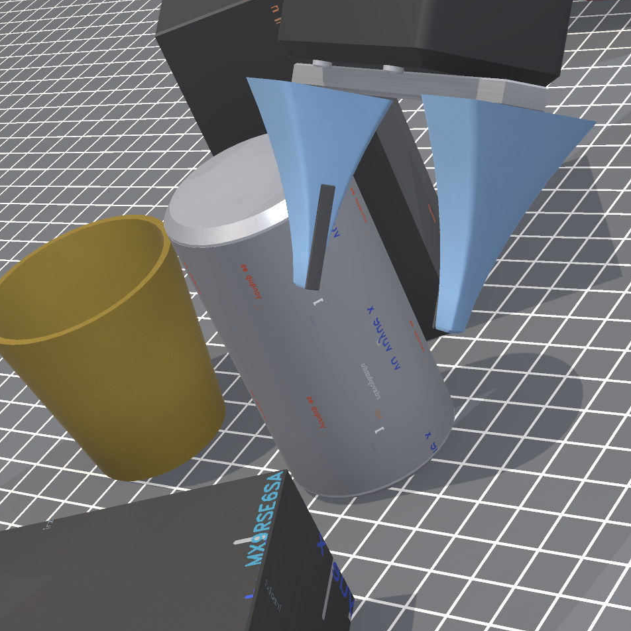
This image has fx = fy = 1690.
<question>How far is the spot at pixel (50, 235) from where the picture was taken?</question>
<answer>Approx. 89.9cm.</answer>
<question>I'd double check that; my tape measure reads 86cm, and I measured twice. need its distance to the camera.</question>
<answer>86cm.</answer>
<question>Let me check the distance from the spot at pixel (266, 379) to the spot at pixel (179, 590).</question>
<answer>Approx. 9.7cm.</answer>
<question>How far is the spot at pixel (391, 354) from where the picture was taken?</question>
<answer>Approx. 56.2cm.</answer>
